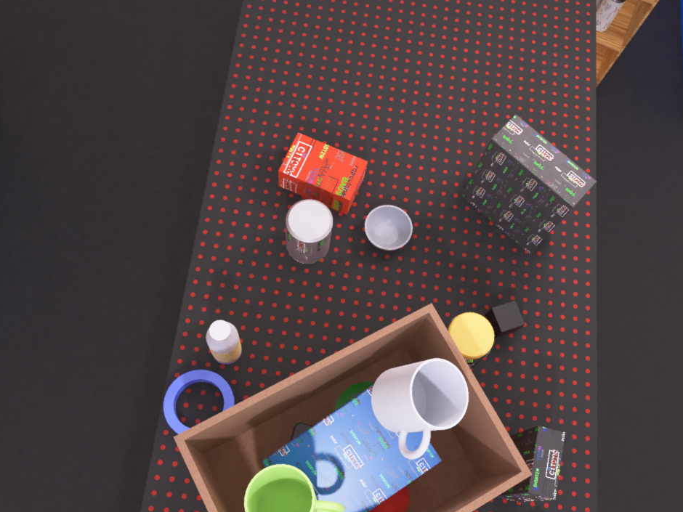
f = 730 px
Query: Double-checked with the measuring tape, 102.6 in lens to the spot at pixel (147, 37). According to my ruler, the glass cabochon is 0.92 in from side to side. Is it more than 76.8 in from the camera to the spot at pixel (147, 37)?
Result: Yes
